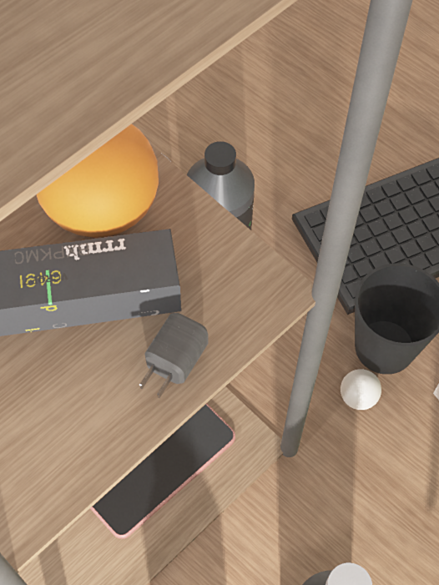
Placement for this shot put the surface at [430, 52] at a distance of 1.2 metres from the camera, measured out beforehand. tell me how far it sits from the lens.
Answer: 1.2 metres
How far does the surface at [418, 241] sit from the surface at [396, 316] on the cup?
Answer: About 0.098 metres
